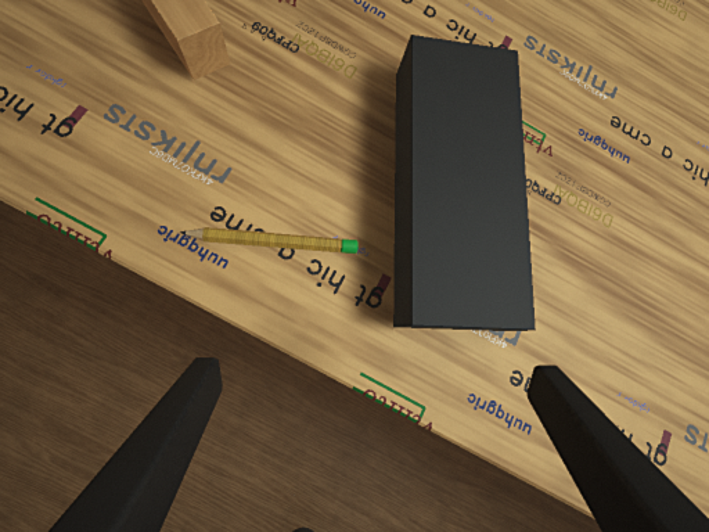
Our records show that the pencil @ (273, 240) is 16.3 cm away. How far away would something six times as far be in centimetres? That comes to 97.8 cm.
